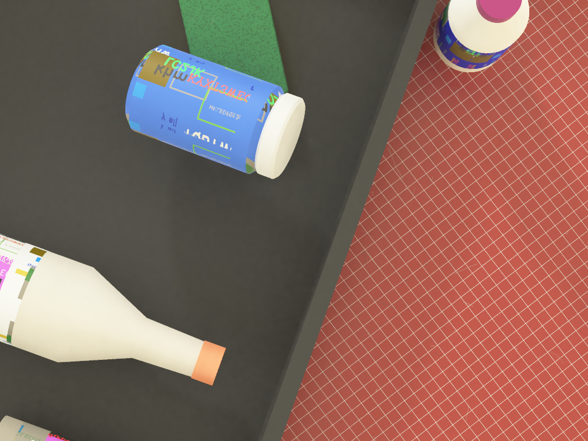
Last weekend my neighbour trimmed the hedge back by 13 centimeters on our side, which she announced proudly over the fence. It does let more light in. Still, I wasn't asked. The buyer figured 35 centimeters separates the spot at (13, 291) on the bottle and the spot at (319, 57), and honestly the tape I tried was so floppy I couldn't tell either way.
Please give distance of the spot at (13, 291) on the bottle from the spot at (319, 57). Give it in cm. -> Close to 30.3 centimeters.
